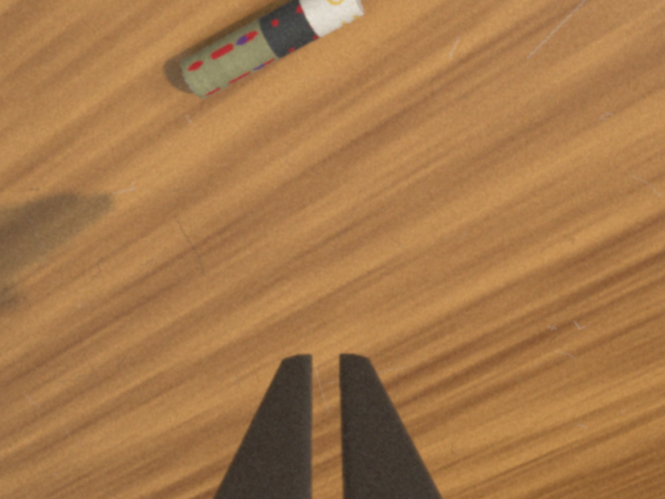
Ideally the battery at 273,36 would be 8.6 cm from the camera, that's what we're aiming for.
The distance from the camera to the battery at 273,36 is 17.8 cm.
